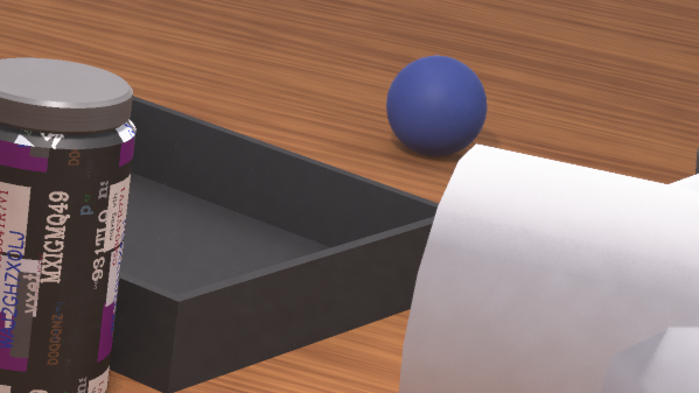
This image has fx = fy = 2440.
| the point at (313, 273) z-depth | 49 in |
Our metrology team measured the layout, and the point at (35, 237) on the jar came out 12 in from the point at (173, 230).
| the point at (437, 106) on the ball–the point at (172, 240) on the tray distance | 10 in |
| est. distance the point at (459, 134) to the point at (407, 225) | 11 in |
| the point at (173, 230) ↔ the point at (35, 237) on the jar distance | 12 in |
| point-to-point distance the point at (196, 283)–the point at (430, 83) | 13 in |
